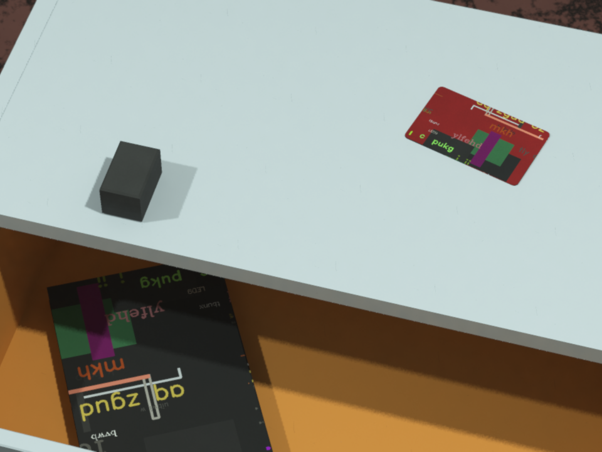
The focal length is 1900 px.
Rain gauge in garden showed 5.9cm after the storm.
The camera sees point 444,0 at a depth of 304cm.
